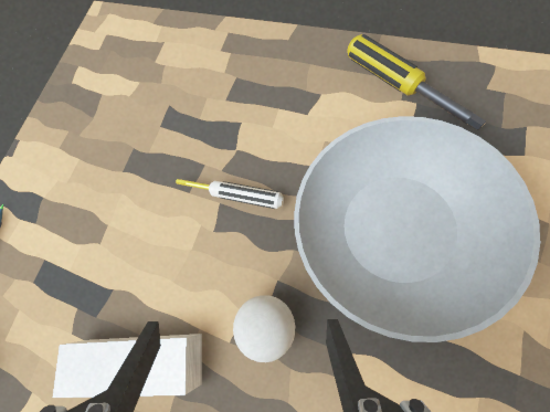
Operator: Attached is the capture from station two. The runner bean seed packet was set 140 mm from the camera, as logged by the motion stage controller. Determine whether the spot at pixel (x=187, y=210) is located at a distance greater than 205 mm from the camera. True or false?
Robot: true
